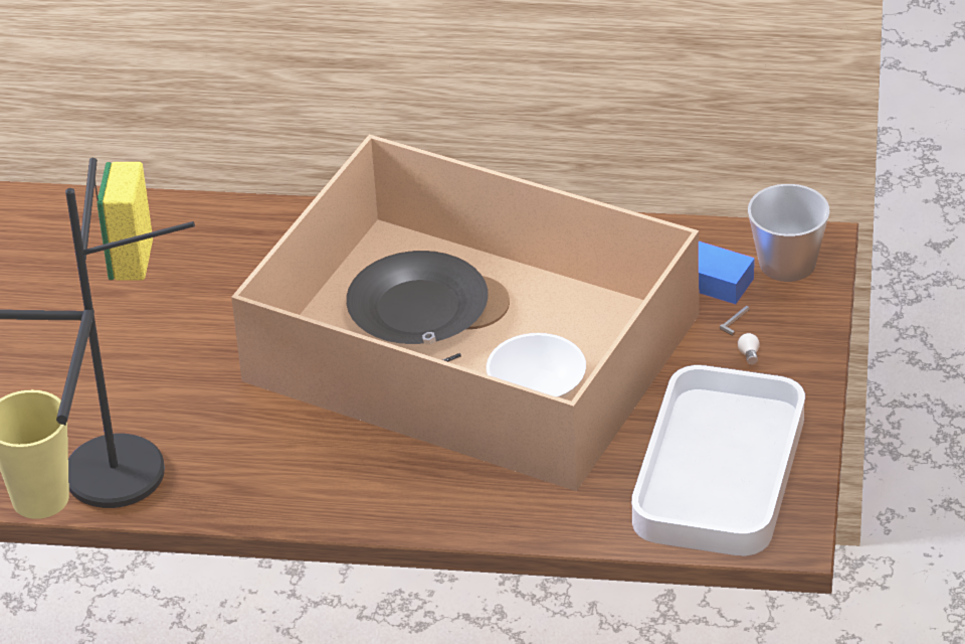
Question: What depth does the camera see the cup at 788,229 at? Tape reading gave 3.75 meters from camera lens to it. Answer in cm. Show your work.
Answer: Distance from the camera = 375.0 cm, as given
No estimate is needed, so the answer is 375.0 cm.
